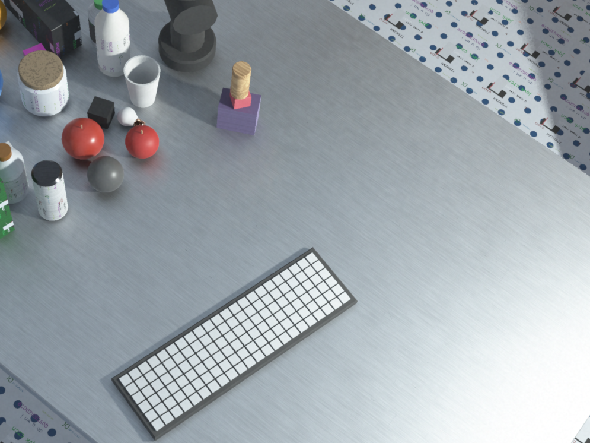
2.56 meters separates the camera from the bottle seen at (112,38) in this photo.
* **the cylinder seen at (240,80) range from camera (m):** 2.48
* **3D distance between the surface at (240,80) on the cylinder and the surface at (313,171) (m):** 0.28
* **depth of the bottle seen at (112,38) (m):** 2.56
